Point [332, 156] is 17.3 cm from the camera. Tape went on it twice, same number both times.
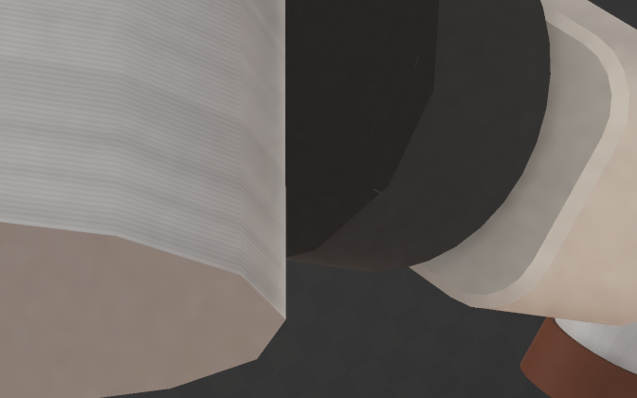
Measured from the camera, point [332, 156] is 17.3 cm away.
